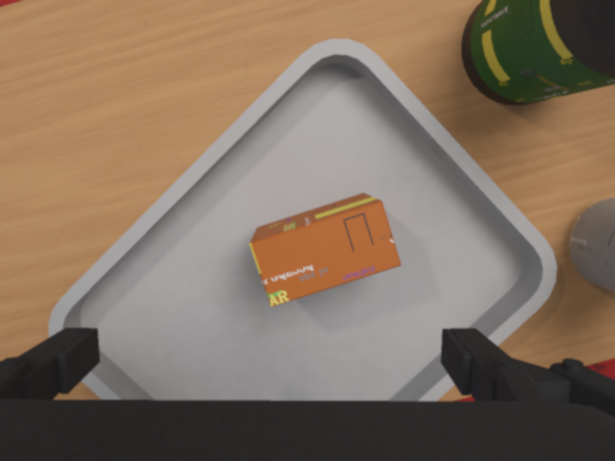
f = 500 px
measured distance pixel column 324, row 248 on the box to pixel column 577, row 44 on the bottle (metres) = 0.126
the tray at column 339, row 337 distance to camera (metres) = 0.295
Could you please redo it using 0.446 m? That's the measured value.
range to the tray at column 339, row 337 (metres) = 0.446
